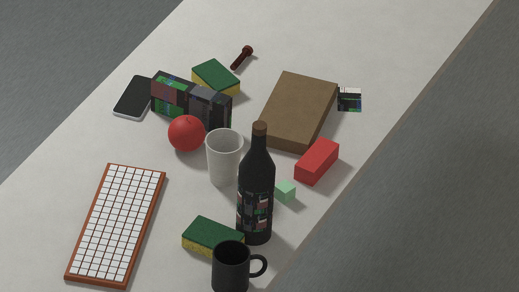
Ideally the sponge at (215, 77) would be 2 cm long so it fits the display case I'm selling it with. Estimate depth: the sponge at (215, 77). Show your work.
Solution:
Physical size ≈ 11.7 cm
Endpoints: (193, 66), (239, 83)
Size in the image = √((239 - 193)² + (83 - 66)²) = 49 px
Focal length ≈ 2030 px
Distance = focal length × physical size / size in the image = 2030 × 11.7 / 49 = 484.7 cm
